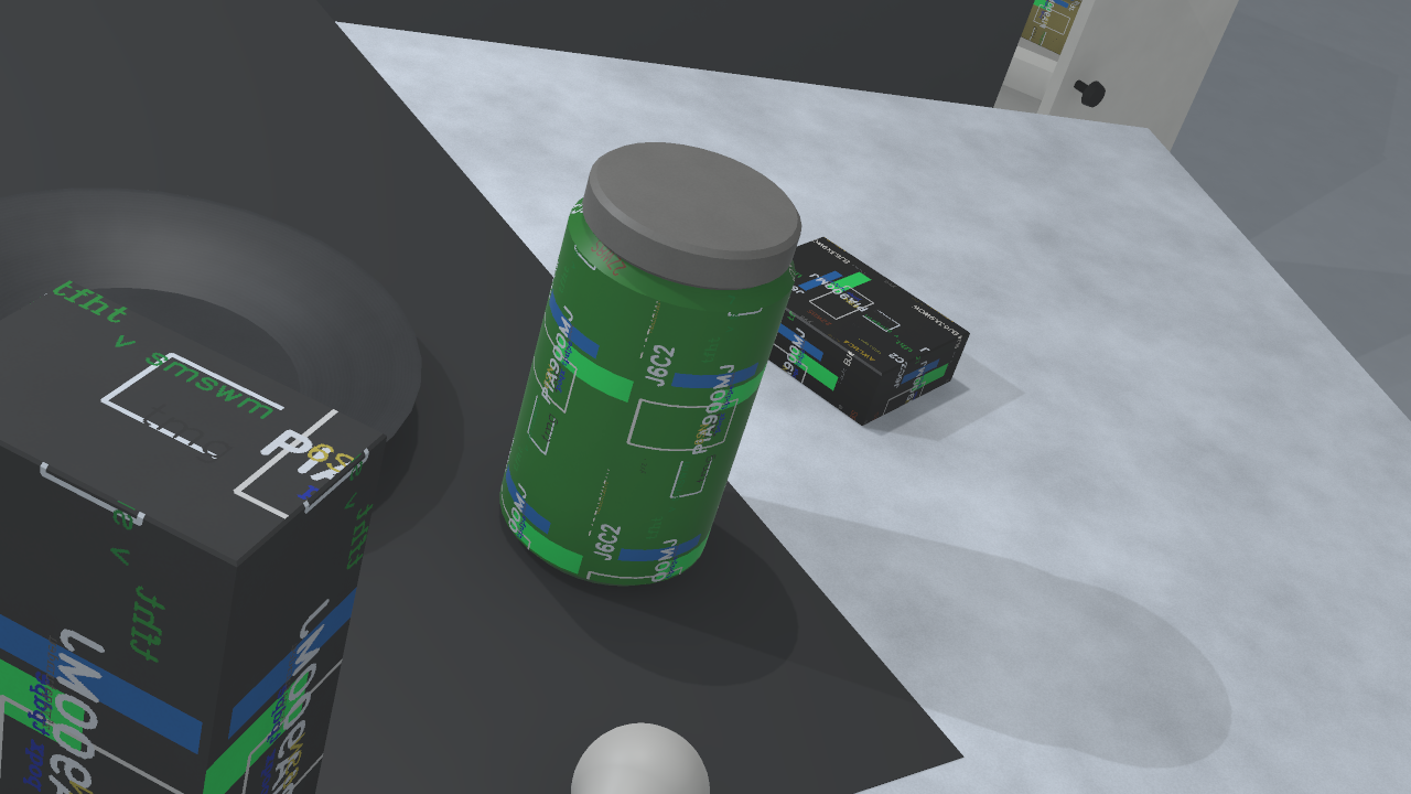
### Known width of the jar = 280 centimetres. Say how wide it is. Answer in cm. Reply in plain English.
Roughly 7.7 centimetres. The 280 centimetres figure must have the wrong number or unit.

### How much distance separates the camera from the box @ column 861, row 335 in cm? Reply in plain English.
The box @ column 861, row 335 sits about 78 centimetres away.

